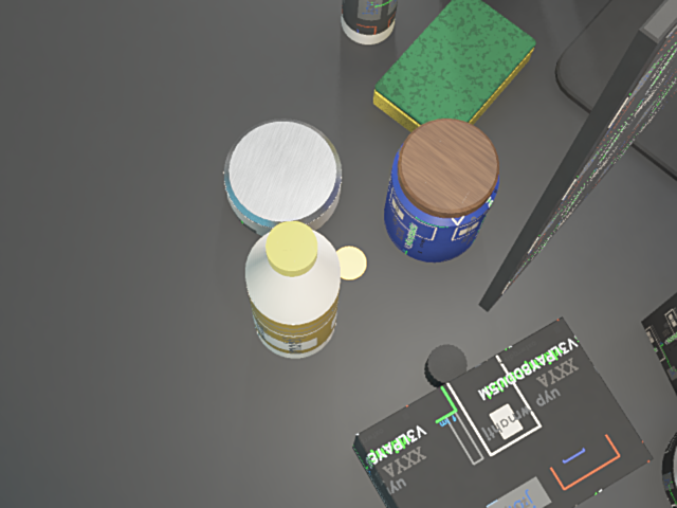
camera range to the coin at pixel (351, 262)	81.7 cm.
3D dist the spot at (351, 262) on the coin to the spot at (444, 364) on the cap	10.5 cm.
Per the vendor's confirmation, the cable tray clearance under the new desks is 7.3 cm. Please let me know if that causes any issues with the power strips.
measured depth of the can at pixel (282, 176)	80 cm.
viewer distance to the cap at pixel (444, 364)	77.3 cm.
